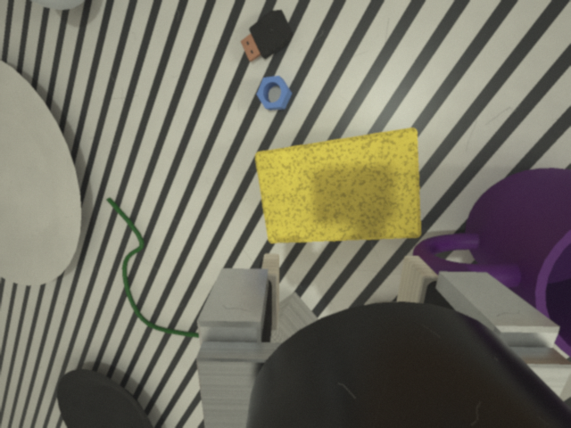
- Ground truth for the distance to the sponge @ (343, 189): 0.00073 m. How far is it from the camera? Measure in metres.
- I think there's been a mix-up: it looks like 0.155 m, not 0.00073 m.
